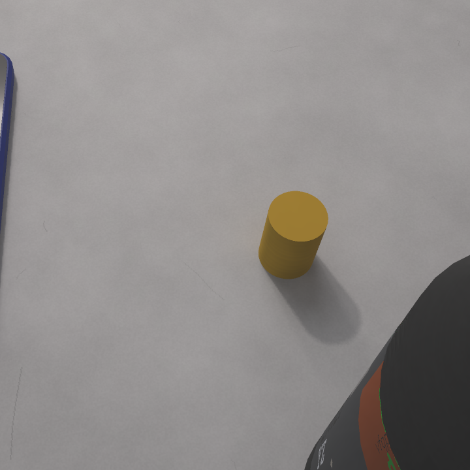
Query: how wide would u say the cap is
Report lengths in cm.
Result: It measures about 2 centimeters.
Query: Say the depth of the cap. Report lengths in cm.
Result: Depth: 25 centimeters.
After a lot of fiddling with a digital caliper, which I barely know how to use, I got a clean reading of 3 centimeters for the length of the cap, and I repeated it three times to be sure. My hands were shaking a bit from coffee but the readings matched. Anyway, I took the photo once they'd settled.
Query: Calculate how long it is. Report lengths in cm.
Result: It's 3 centimeters long.
